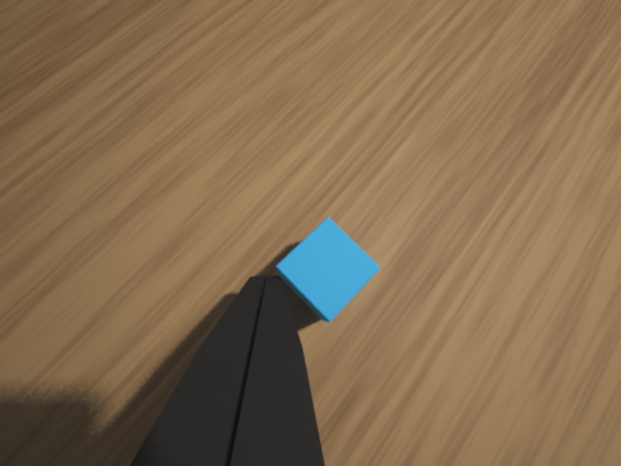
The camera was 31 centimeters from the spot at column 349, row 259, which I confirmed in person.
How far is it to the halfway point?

15.5 centimeters

